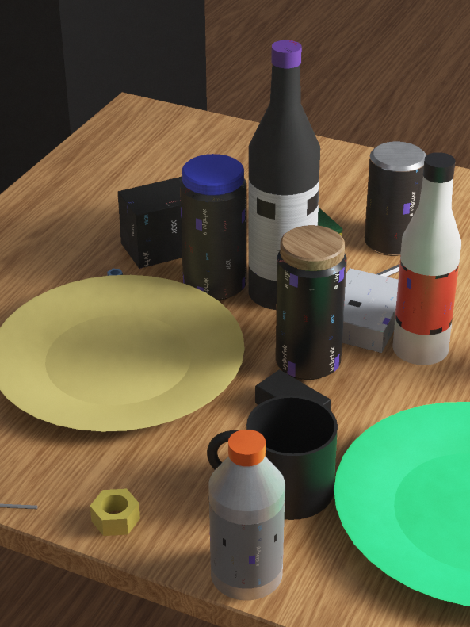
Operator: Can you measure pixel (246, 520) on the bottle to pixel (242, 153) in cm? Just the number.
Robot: 78.3
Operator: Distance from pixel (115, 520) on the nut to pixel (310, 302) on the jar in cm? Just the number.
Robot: 29.4
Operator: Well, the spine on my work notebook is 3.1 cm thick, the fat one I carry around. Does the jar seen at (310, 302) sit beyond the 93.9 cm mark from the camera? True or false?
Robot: true
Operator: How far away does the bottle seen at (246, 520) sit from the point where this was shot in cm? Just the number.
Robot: 104.9
